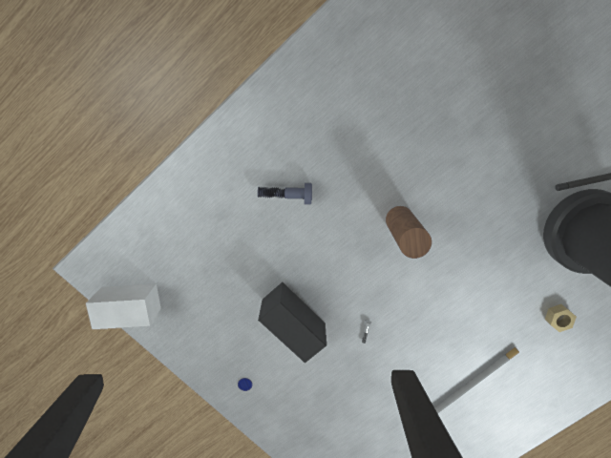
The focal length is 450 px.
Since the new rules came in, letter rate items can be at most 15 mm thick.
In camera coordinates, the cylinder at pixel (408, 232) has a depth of 412 mm.
